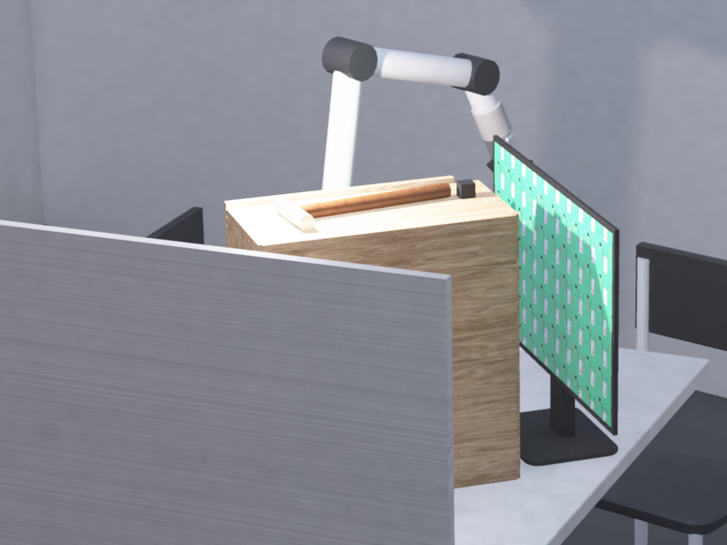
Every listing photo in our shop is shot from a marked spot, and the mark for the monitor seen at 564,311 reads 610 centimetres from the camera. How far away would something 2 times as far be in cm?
1220

